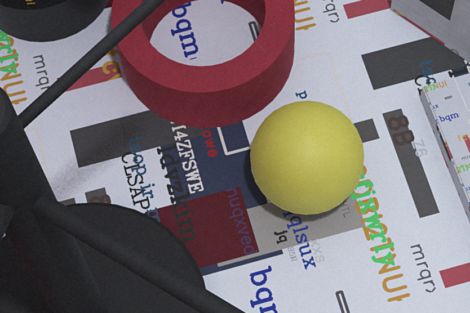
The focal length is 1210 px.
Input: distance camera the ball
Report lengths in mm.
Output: 674 mm
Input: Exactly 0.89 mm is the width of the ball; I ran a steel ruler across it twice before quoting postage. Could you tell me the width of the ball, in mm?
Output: That 0.89 mm doesn't fit this picture. I'd estimate 65 mm.
